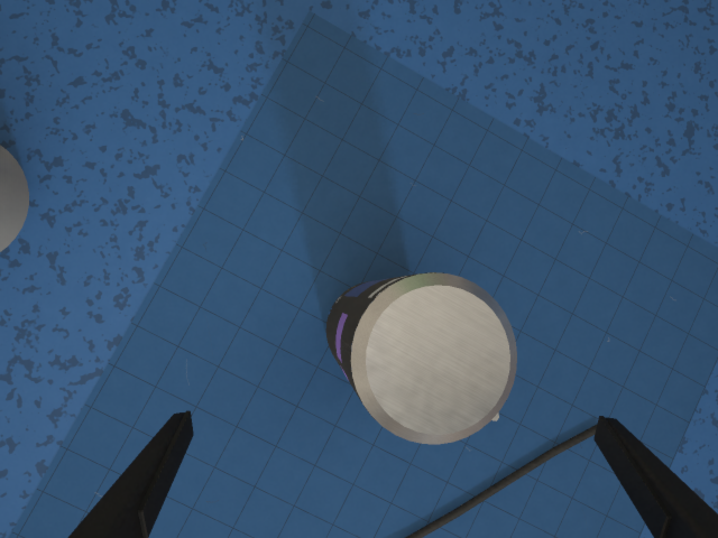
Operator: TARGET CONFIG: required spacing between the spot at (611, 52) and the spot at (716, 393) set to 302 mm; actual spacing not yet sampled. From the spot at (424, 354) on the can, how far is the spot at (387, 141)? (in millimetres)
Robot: Around 171 mm.
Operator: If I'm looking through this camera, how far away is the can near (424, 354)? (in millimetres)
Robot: About 155 mm from the camera.
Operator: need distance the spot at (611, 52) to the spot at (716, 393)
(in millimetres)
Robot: Straight line: 219 mm.
